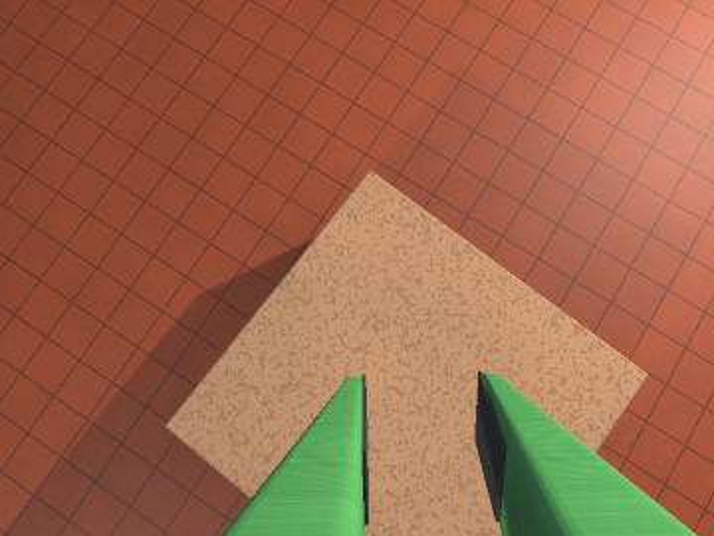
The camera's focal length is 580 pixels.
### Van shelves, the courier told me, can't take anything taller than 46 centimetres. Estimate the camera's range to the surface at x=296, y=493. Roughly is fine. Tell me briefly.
9 centimetres.

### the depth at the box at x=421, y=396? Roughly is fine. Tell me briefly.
Close to 25 centimetres.

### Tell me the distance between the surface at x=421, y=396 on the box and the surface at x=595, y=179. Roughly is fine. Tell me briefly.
~18 centimetres

